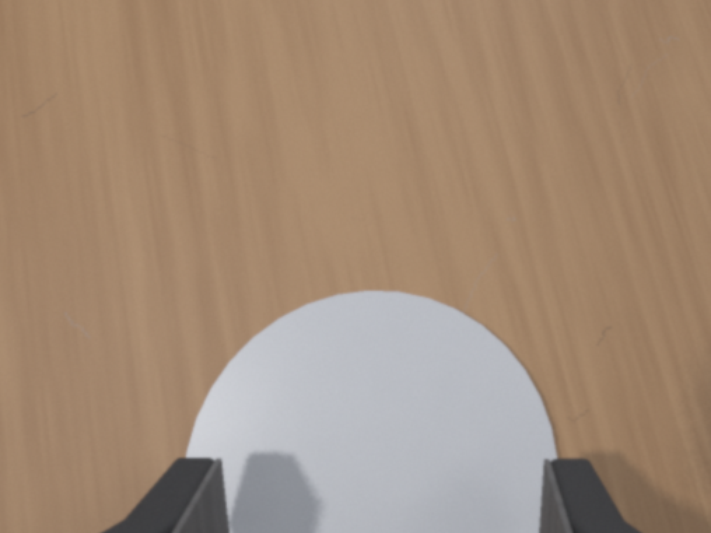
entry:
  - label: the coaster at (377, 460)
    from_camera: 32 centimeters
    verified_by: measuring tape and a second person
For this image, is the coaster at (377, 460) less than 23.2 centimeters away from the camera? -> No.
